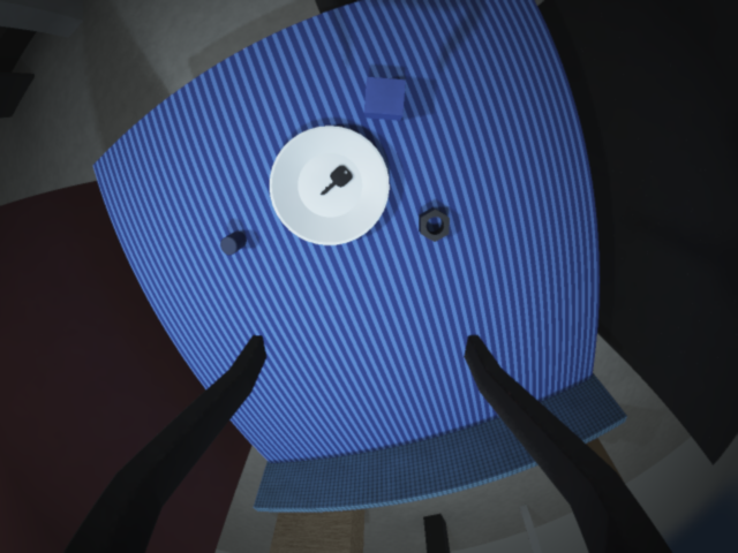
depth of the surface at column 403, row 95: 0.297 meters
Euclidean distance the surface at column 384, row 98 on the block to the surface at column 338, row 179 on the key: 0.121 meters
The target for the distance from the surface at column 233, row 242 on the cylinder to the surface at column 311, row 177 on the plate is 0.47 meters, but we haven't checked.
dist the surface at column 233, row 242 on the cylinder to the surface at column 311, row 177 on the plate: 0.138 meters
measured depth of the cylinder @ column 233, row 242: 0.376 meters
